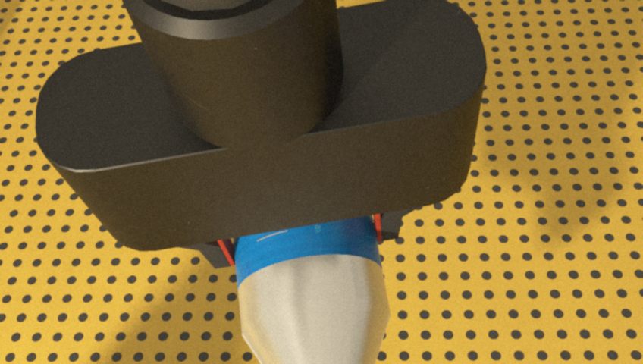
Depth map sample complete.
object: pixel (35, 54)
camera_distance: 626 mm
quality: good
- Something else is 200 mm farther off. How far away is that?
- 826 mm
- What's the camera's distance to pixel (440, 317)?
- 463 mm
